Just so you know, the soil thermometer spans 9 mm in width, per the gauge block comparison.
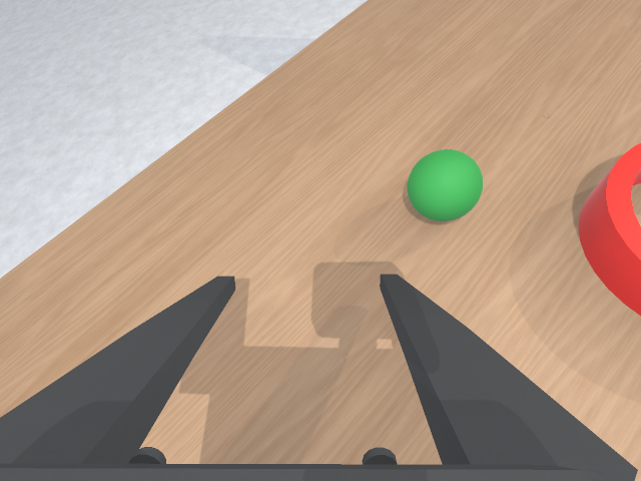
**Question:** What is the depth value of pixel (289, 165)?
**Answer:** about 213 mm

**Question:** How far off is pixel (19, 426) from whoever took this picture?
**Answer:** about 65 mm

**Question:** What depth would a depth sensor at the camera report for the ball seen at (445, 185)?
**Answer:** about 144 mm

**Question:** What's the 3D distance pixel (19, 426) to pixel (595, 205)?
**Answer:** about 204 mm

